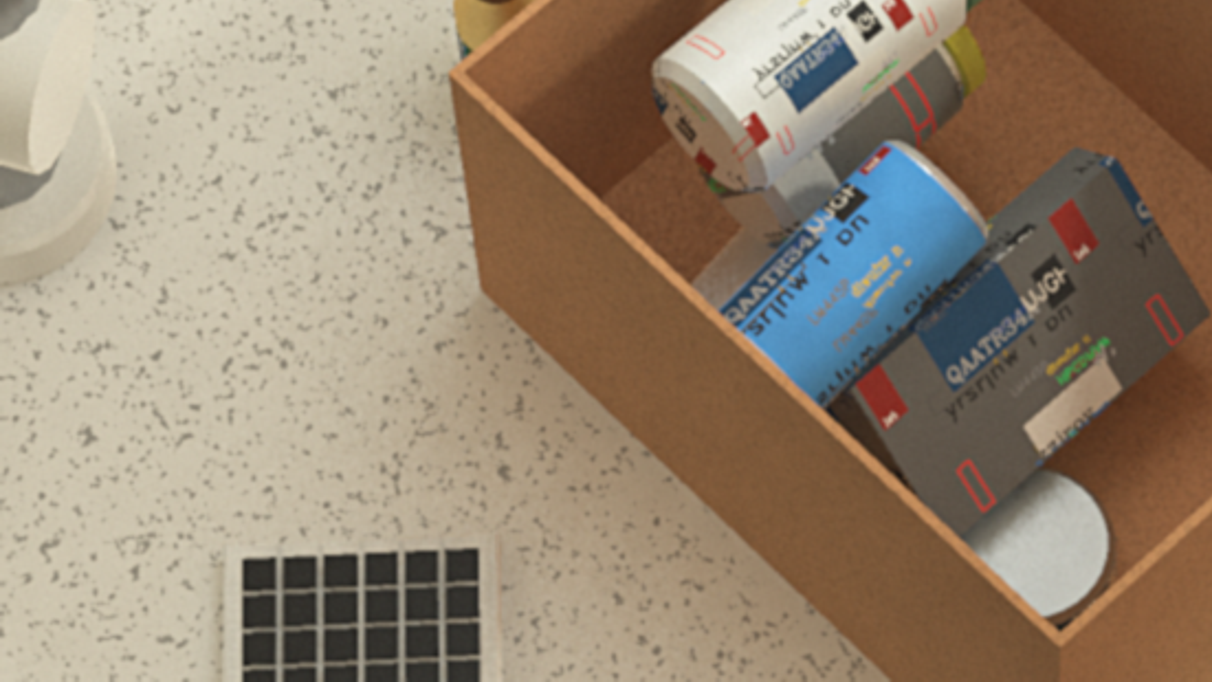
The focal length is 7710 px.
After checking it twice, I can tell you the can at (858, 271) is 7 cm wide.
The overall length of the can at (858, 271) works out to 12 cm.
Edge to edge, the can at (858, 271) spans 7 cm.
